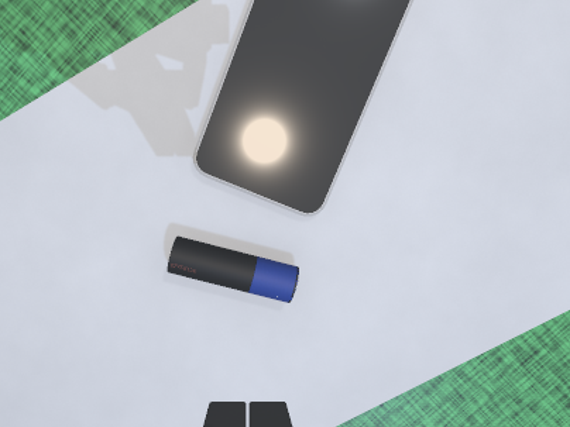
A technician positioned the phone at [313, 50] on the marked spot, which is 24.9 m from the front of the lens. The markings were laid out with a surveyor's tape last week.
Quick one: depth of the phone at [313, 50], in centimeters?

That 24.9 m doesn't fit this picture. I'd estimate 24.9 cm.

